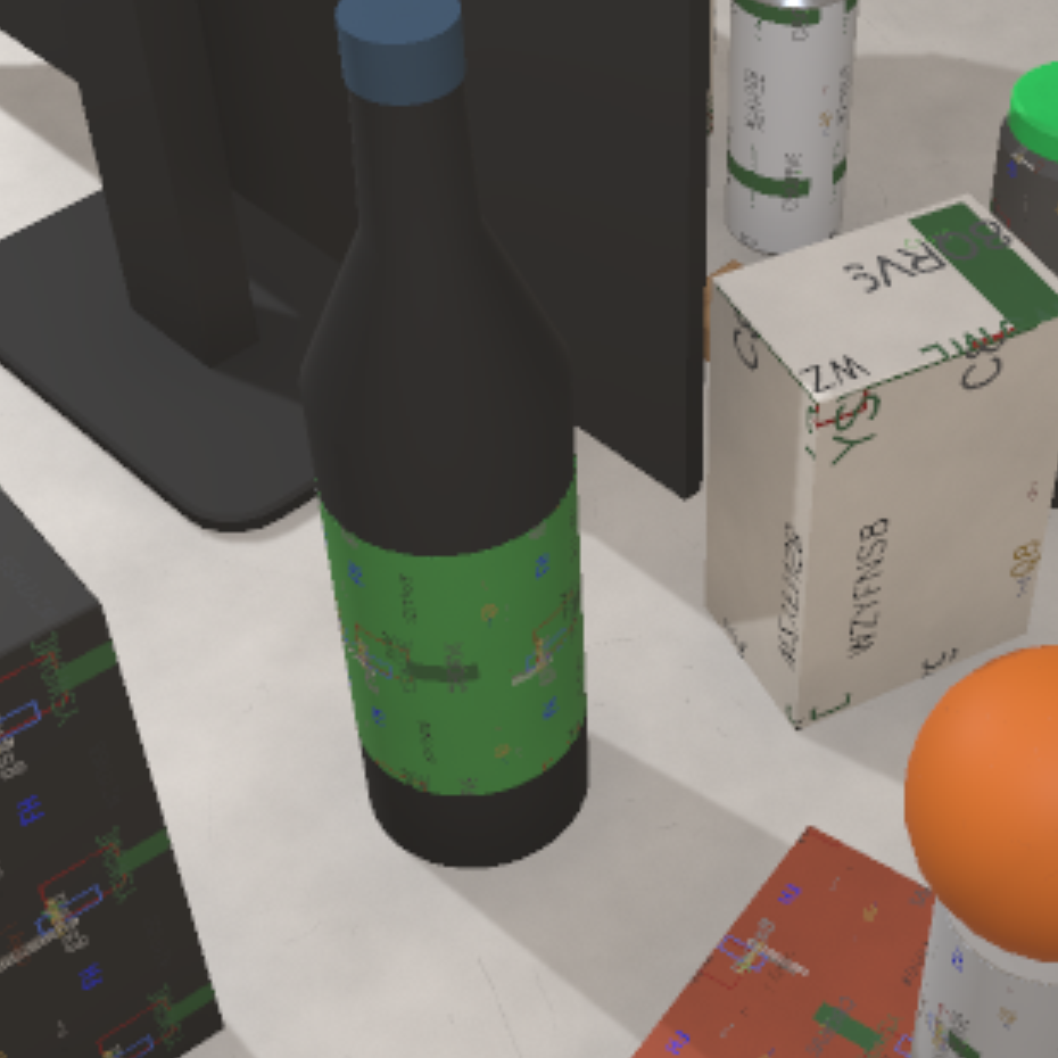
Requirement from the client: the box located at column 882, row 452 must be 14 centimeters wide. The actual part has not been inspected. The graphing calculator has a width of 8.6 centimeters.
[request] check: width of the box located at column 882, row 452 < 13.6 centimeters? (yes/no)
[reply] Yes
